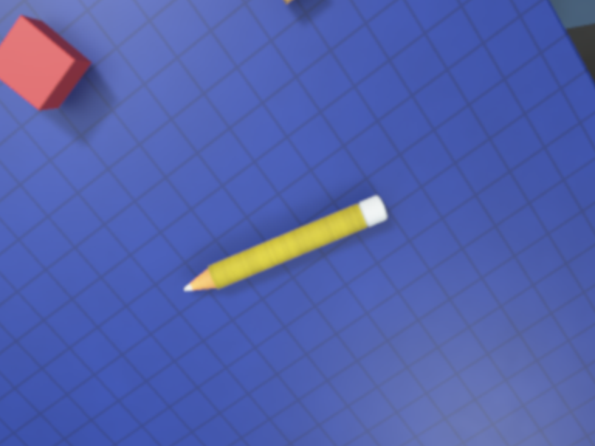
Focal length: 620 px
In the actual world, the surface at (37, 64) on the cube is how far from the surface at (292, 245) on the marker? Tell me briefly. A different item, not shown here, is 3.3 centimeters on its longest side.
Somewhere around 14.3 centimeters.
